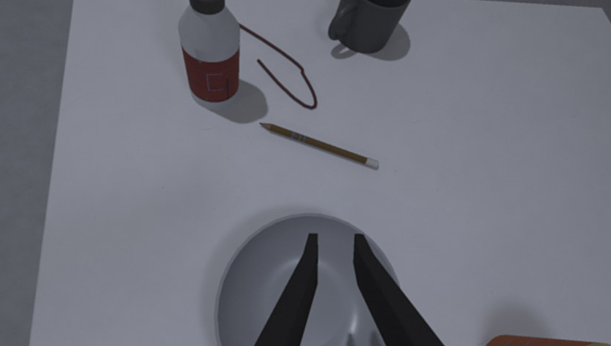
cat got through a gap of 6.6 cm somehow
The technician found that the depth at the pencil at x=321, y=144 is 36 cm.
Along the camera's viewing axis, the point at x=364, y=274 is 12 cm out.
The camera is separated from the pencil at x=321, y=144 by 36 cm.
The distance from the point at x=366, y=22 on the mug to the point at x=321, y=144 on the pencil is 16 cm.
